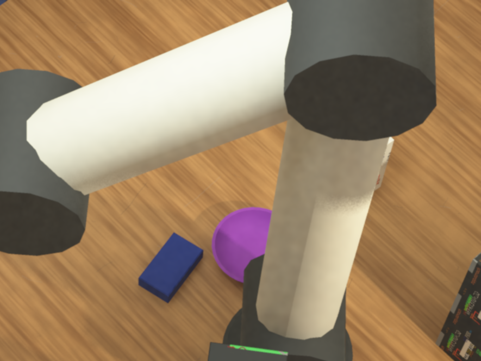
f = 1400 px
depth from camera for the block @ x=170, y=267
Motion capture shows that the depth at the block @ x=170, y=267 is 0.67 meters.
0.67 meters
